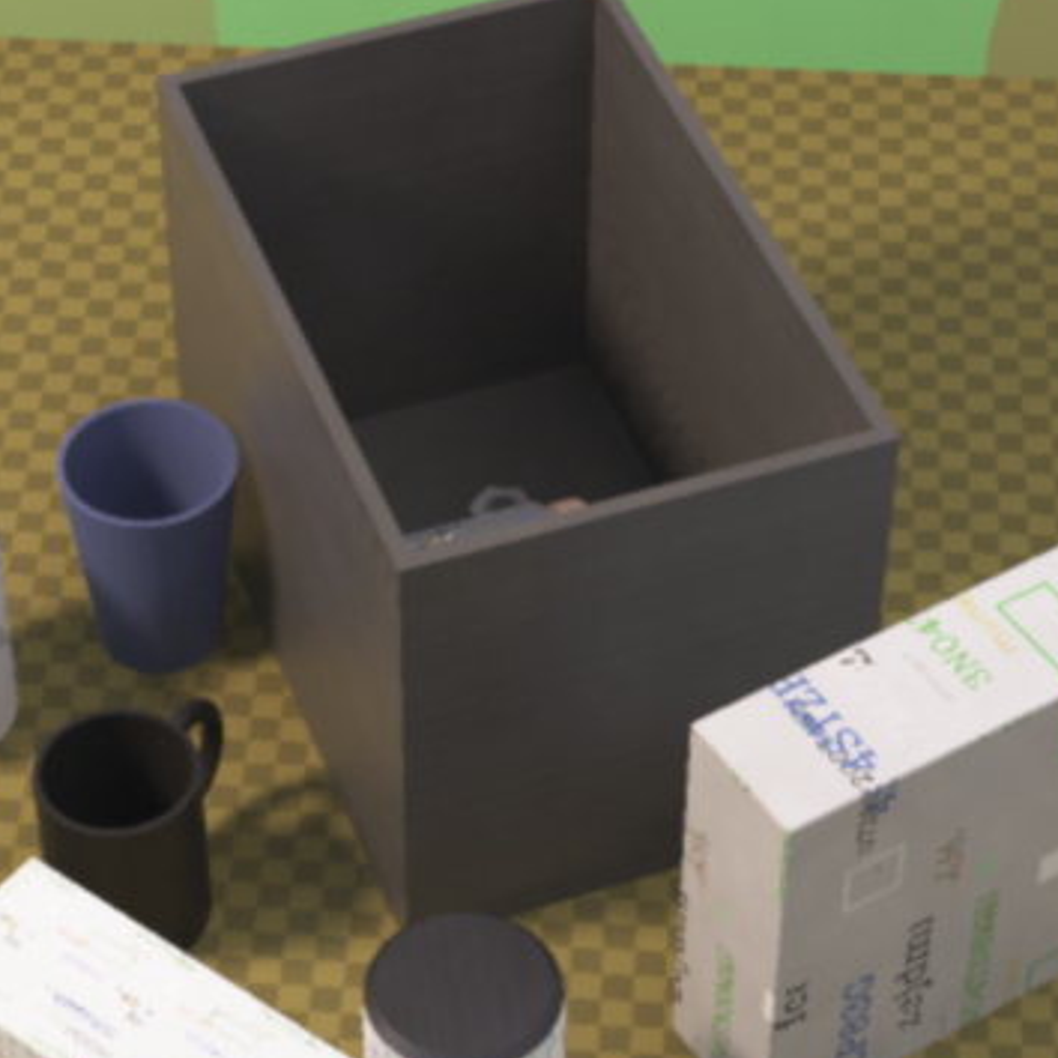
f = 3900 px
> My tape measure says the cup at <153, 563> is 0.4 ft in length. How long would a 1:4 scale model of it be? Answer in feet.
0.1
